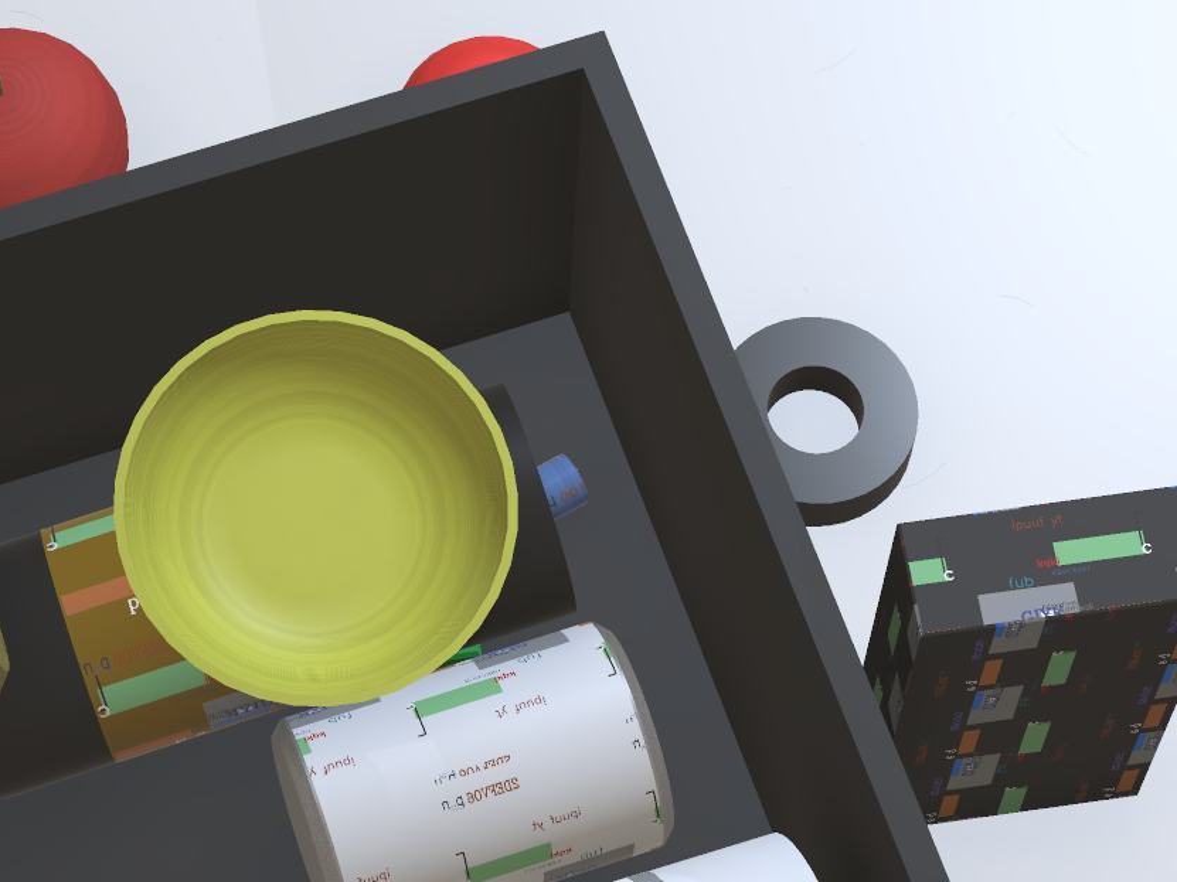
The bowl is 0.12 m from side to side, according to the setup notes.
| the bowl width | 0.12 m |
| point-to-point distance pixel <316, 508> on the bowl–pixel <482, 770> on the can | 0.09 m |
